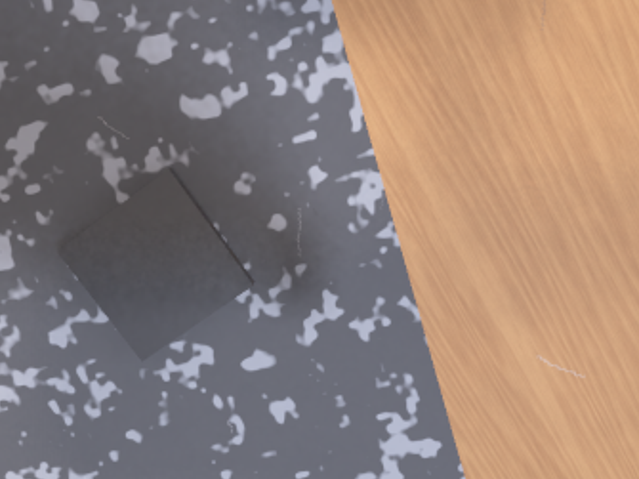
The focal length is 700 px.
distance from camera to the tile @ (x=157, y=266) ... 23.4 cm
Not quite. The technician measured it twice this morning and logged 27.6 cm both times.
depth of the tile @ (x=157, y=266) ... 27.6 cm
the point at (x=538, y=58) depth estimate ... 27.7 cm
